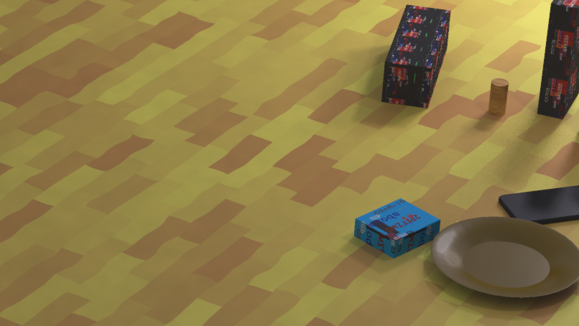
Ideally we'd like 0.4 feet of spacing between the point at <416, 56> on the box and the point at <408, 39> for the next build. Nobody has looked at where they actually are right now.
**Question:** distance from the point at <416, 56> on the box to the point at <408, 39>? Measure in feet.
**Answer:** Approx. 0.2 feet.

